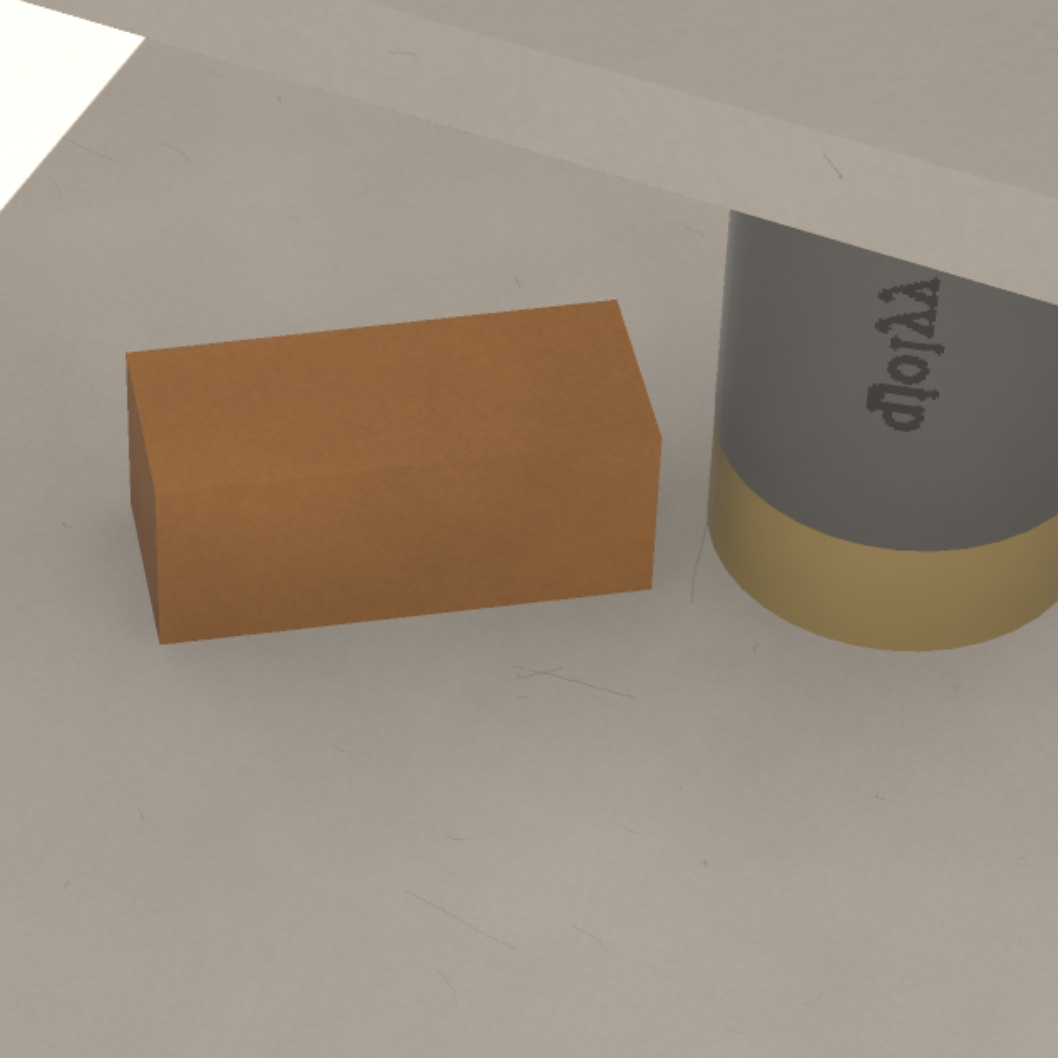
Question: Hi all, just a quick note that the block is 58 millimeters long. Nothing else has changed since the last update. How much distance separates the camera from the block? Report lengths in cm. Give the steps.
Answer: Real span: about 5.8 cm (as stated)
Endpoints: (130, 500), (659, 441)
Span in the image = sqrt((659 - 130)^2 + (500 - 441)^2) = 532 px
Focal length: about 4870 px
Depth = focal length * real span / span in the image = 4870 * 5.8 / 532 = 53.1 cm
